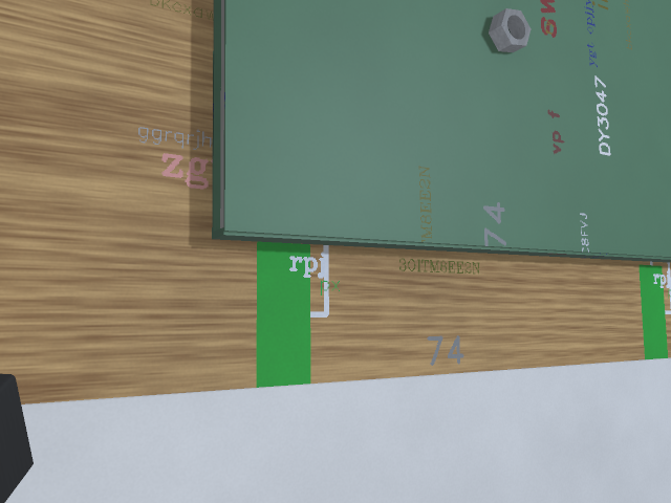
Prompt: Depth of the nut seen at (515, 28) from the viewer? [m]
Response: 0.219 metres

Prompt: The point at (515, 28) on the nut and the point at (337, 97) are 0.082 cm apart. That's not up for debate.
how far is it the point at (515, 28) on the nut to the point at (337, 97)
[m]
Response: 0.082 cm can't be right. It looks like about 0.082 metres.

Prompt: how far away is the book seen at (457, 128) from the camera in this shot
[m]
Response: 0.204 metres

